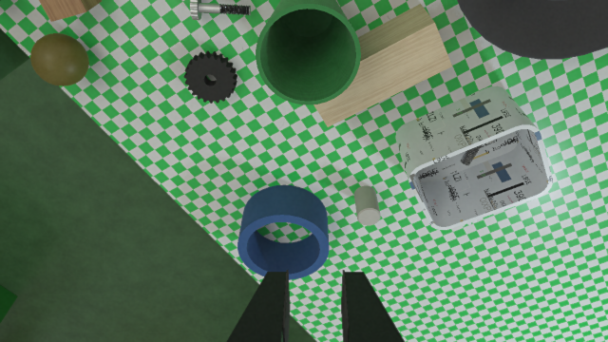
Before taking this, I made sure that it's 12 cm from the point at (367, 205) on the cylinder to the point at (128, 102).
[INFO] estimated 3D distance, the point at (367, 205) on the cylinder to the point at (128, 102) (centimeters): 12
